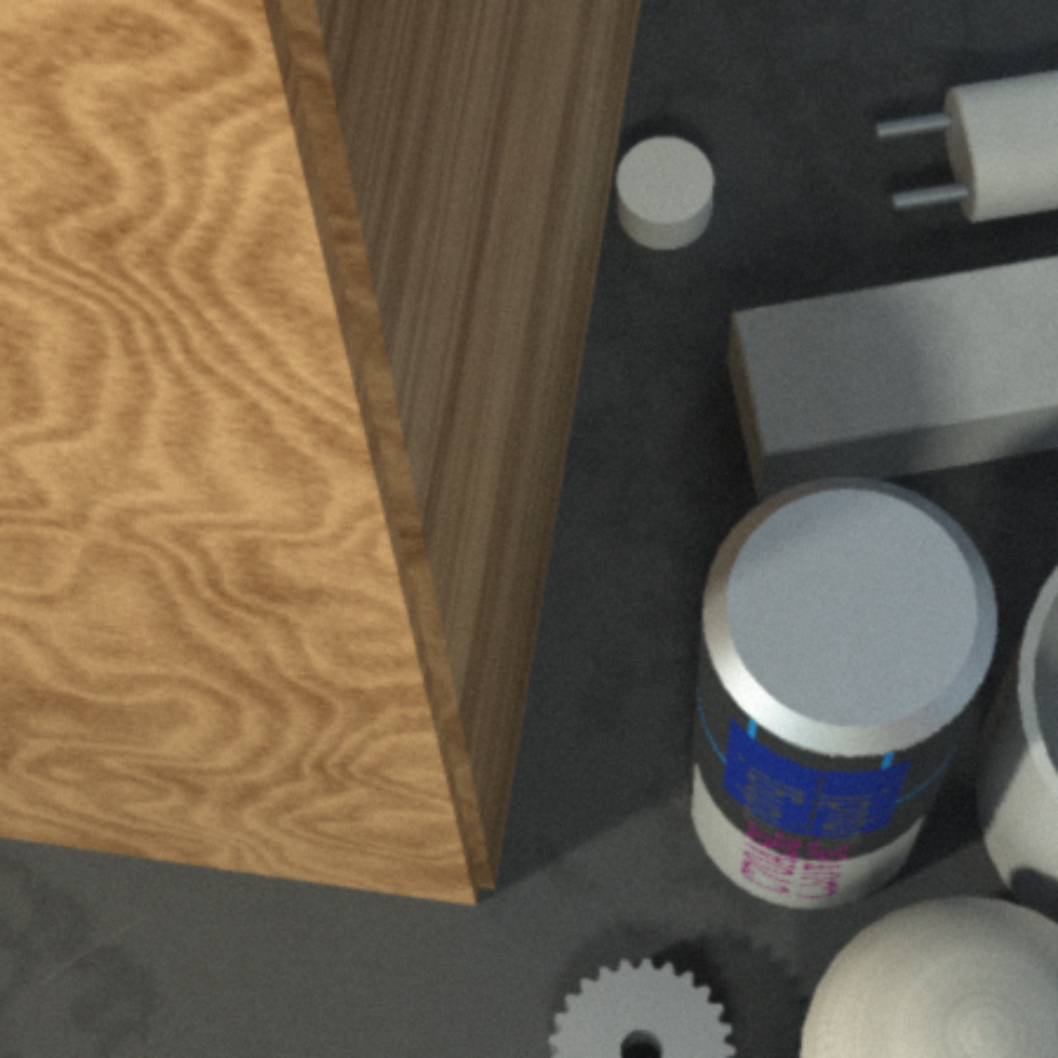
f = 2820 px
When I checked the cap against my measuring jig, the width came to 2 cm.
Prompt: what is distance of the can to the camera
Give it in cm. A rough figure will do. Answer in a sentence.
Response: Seen from the camera, the can lies at a depth of 46 cm.

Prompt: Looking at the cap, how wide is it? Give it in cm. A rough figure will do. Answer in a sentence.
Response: The true width of the cap is 2 cm.

